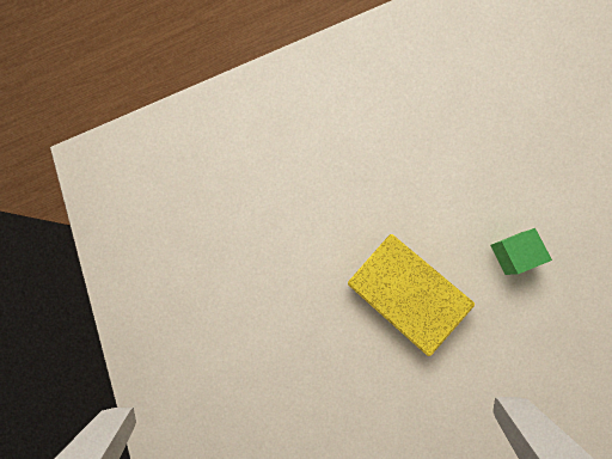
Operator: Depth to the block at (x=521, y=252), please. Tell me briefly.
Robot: Looks like 14 inches.
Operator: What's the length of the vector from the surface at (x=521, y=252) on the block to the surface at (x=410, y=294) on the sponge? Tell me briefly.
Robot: Estimated: 4 inches.
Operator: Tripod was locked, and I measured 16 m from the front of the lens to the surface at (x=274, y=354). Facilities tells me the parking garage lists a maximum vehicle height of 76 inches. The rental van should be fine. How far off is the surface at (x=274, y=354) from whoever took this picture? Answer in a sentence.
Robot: It looks closer to 16 inches, so I'd double-check that 16 m.
